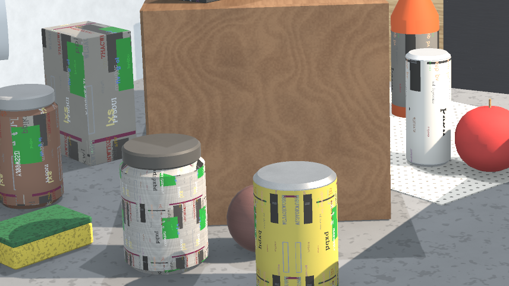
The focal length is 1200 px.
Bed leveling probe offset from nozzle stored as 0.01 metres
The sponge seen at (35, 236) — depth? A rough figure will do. 1.16 metres.
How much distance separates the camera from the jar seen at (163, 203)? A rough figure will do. 1.11 metres.
